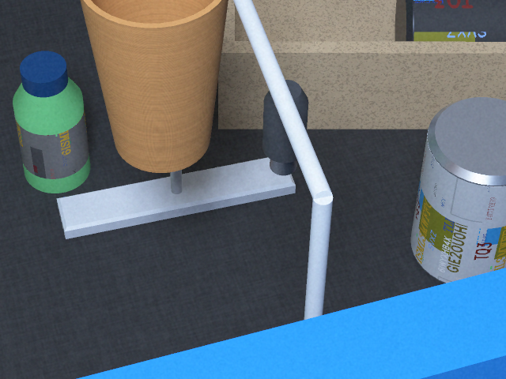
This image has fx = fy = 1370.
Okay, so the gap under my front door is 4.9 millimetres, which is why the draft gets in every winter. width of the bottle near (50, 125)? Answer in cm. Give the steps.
Depth ≈ 90.7 cm
Endpoints: (17, 127), (85, 116)
Size in pixels = √((85 − 17)² + (127 − 116)²) = 69 px
True size = depth × size in pixels / focal length = 90.7 × 69 / 1370 = 4.6 cm
